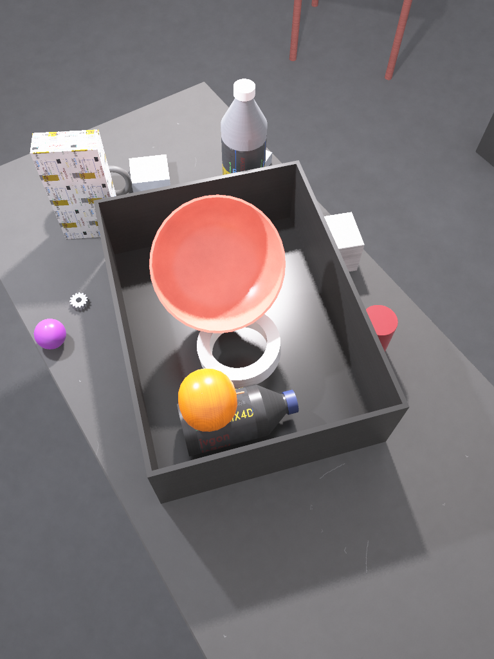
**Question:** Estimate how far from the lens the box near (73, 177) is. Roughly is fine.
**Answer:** 80 cm.

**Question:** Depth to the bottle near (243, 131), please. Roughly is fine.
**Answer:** 81 cm.

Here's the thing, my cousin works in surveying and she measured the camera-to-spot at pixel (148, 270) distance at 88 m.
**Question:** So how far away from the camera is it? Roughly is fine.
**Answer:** That 88 m doesn't fit this picture. I'd estimate 88 cm.

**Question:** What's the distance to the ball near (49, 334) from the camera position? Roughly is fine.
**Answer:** 78 cm.

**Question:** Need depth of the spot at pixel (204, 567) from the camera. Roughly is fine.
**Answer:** 67 cm.

